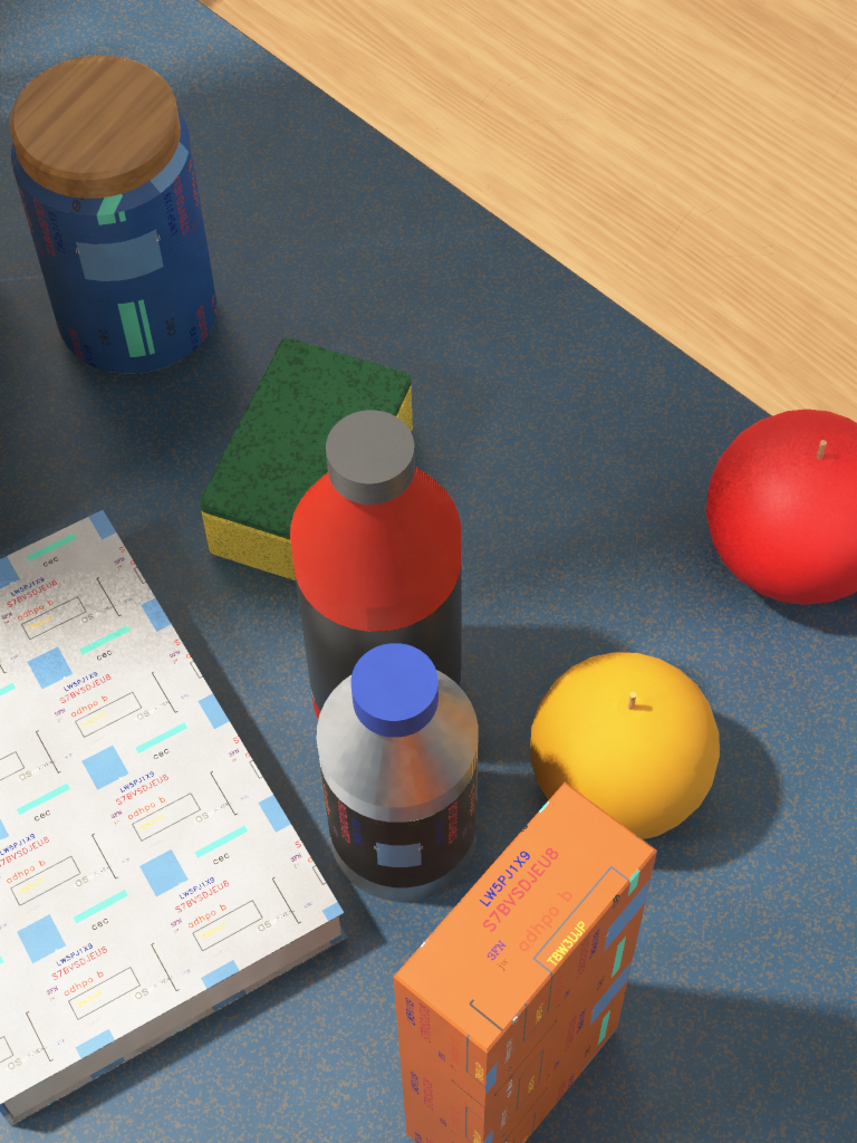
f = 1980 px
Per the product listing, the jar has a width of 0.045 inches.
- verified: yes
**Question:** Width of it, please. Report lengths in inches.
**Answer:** Roughly 2.8 inches. The 0.045 inches figure must have the wrong number or unit.

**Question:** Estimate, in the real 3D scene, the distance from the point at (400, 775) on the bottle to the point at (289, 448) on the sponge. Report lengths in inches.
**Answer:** ~7.8 inches

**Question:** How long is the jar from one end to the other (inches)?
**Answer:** ~5.7 inches

